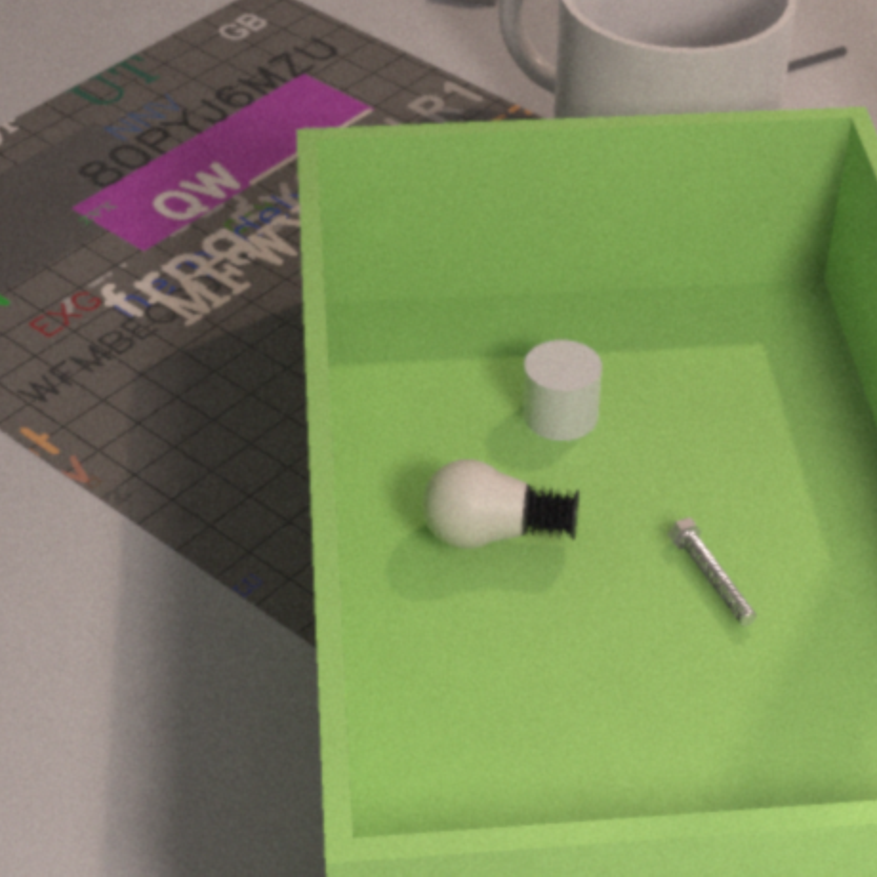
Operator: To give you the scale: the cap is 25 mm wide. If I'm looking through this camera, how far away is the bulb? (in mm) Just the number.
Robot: 603
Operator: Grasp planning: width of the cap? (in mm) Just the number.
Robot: 25
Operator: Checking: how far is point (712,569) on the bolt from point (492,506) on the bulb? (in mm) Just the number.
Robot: 72
